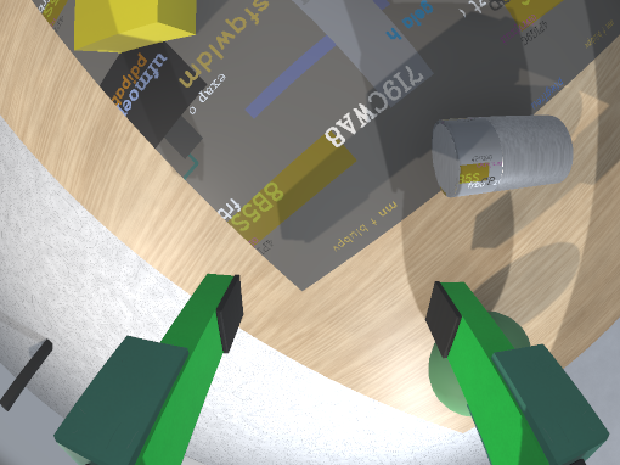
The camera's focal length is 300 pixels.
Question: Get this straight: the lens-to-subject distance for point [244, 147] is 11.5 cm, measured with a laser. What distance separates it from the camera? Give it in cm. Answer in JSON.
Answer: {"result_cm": 11.5}

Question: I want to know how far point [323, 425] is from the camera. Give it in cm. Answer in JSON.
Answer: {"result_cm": 122.5}

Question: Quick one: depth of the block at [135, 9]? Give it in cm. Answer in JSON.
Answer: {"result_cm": 6.4}

